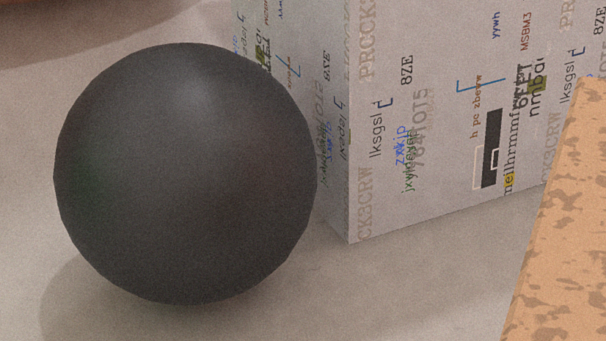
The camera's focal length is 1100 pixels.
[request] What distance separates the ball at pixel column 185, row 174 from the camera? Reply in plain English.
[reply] It's about 21 centimetres away.
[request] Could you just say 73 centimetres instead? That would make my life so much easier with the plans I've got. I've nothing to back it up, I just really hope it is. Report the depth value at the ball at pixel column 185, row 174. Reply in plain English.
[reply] Around 21 centimetres.
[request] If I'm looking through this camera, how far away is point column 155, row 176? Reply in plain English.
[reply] Roughly 21 centimetres from the viewpoint.
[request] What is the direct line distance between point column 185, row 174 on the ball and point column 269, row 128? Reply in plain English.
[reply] Just about 2 centimetres.
